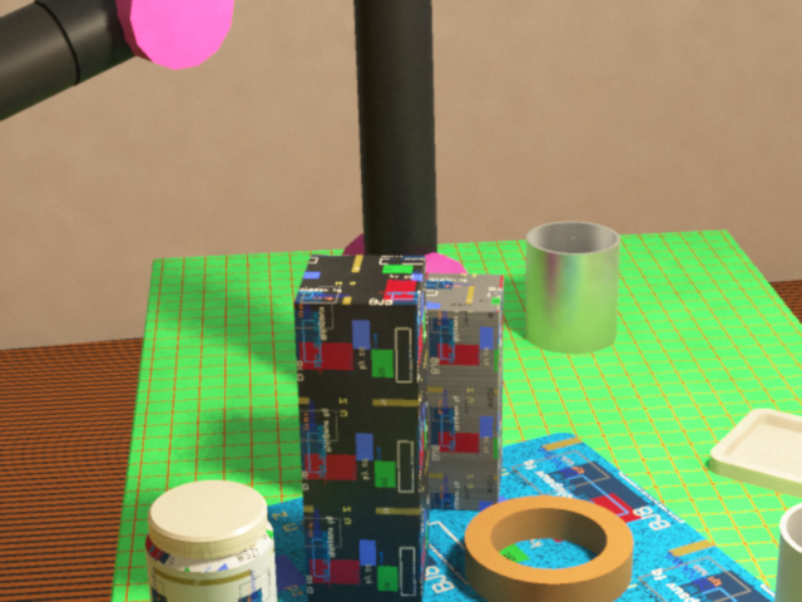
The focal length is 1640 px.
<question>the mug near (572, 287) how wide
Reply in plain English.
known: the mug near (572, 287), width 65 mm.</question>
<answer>65 mm</answer>
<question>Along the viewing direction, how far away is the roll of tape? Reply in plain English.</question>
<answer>That's 921 mm.</answer>
